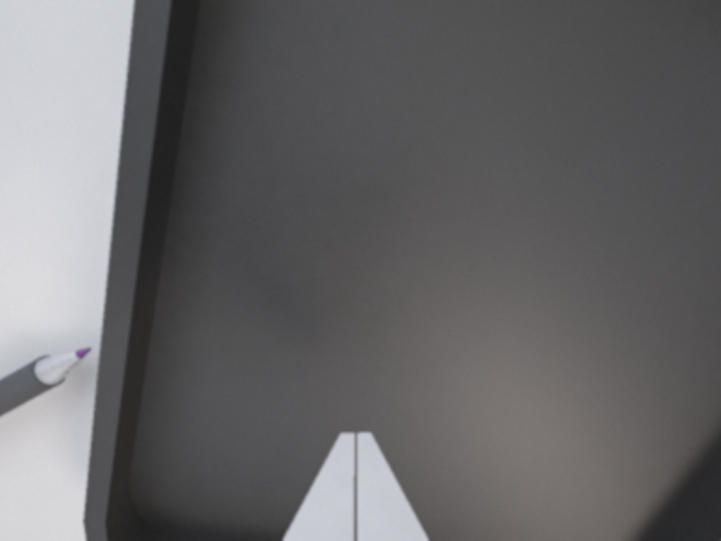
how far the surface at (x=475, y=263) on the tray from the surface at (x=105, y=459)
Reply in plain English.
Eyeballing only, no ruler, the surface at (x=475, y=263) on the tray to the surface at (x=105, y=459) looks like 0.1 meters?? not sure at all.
The Euclidean distance from the surface at (x=475, y=263) on the tray to the surface at (x=105, y=459) measures 0.123 meters.
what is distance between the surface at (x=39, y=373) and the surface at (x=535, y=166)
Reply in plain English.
Measured point to point, the surface at (x=39, y=373) and the surface at (x=535, y=166) are 0.154 meters apart.
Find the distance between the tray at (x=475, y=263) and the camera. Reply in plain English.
The z-distance from the camera to the tray at (x=475, y=263) is 0.117 meters.
